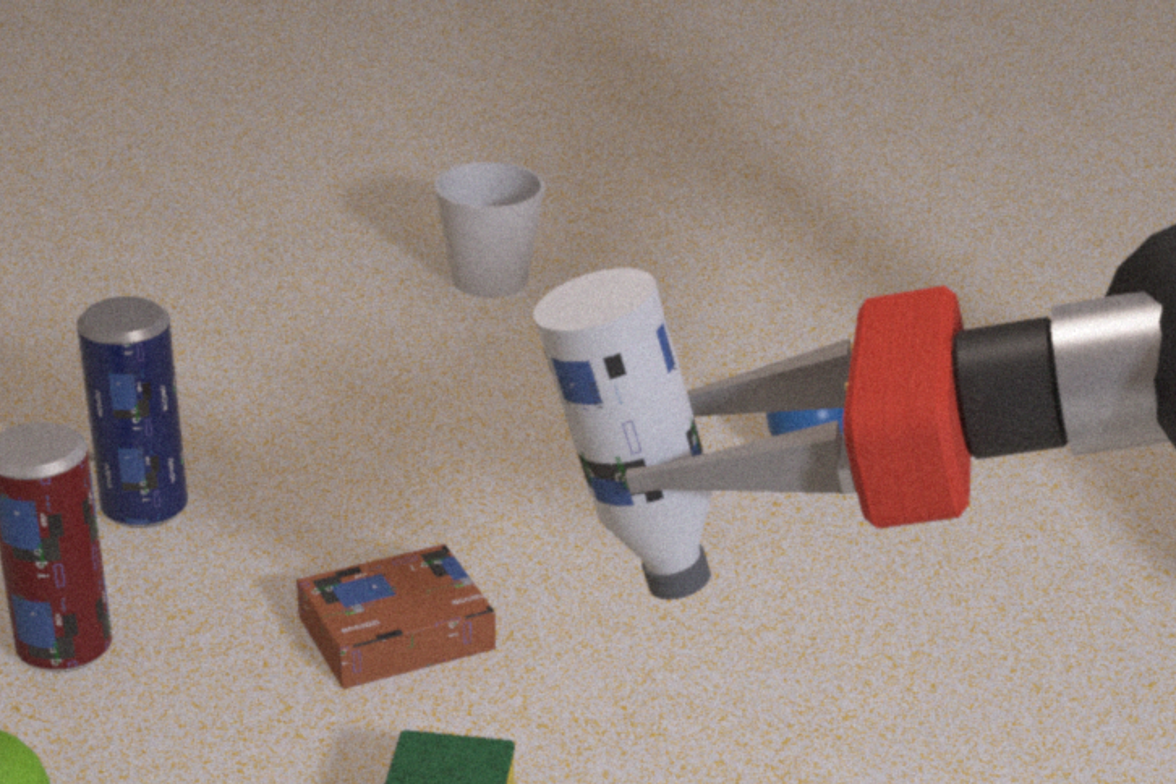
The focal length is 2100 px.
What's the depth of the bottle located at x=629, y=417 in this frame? 90 cm
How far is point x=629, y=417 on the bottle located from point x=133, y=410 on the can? 43 cm
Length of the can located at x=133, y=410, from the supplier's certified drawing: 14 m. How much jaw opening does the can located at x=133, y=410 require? 5 cm
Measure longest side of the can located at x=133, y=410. About 14 cm, going by the photo. Is 14 m a typo?
